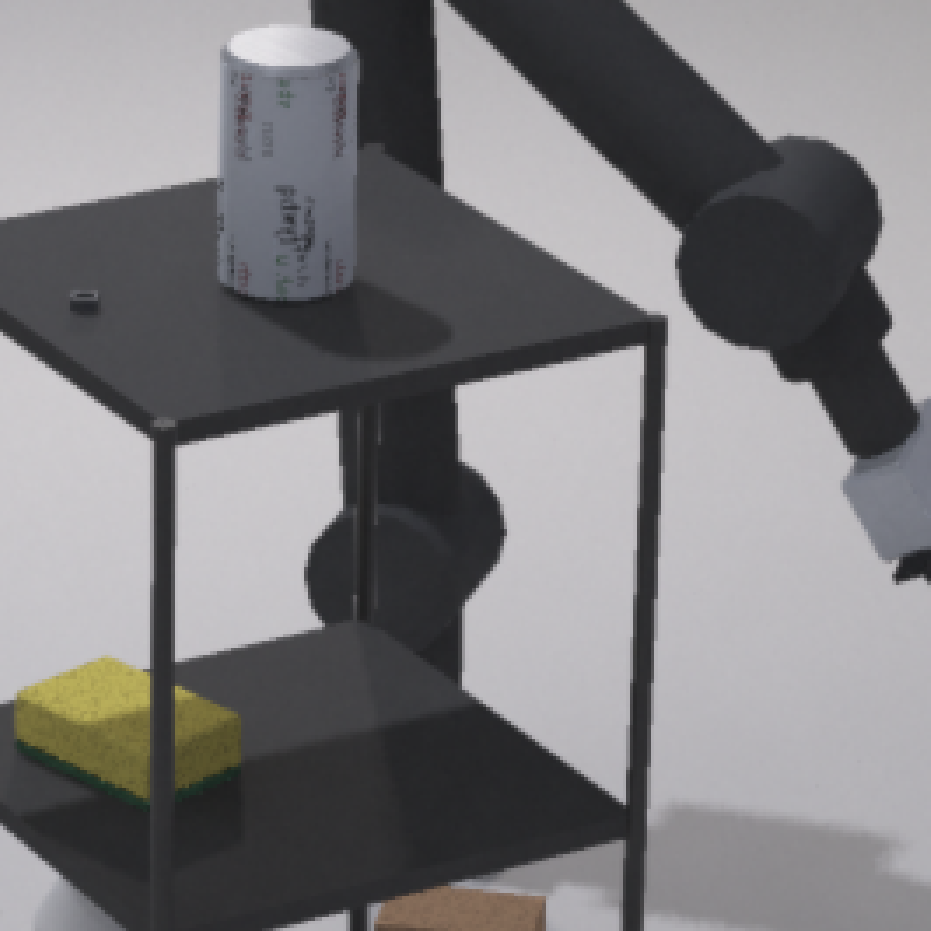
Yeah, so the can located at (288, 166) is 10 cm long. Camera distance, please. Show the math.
Physical size ≈ 10.0 cm (your figure)
Edges: (287, 29), (287, 302)
Apparent size = 302 - 29 = 273 px
Focal length ≈ 6260 px
Distance from the camera = focal length · physical size / apparent size = 6260 · 10.0 / 273 = 229.3 cm
